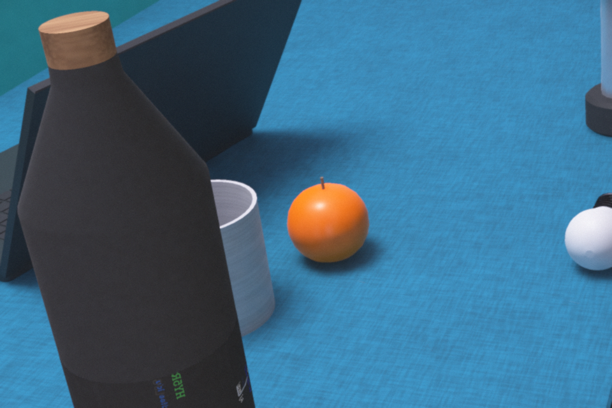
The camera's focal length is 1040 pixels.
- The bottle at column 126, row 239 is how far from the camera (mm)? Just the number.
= 442
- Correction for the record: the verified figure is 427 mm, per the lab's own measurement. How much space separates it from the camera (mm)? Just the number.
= 427
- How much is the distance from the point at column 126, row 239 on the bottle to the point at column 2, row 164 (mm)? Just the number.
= 708
